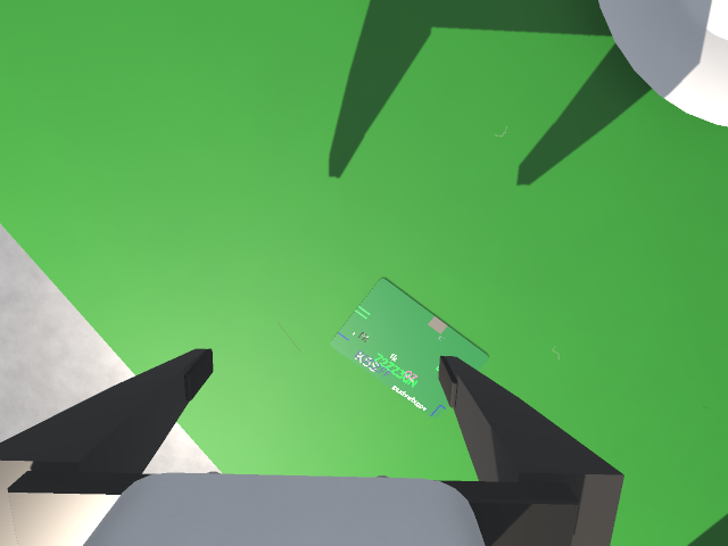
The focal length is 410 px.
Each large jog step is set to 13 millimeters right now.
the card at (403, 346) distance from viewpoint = 253 millimeters
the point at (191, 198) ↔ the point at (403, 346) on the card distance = 153 millimeters
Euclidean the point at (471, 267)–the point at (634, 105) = 125 millimeters
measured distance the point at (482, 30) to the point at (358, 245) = 133 millimeters
